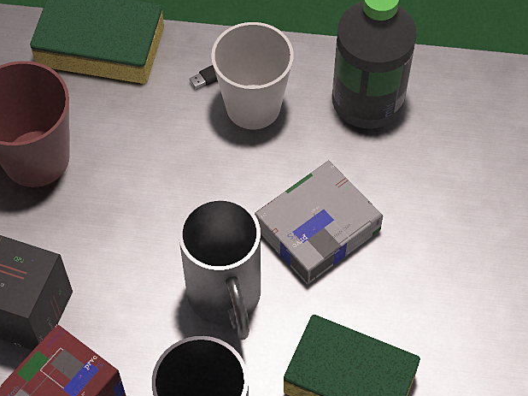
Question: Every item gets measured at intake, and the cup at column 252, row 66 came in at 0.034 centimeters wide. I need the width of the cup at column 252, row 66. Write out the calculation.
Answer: 0.034 centimeters can't be right, so I'll go by the picture.
Distance from the camera ≈ 106.3 cm
Edges: (213, 65), (286, 83)
Apparent size = √((286 − 213)² + (83 − 65)²) = 75 px
Focal length ≈ 1180 px
Actual size = distance from the camera × apparent size ÷ focal length = 106.3 × 75 ÷ 1180 = 6.8 cm
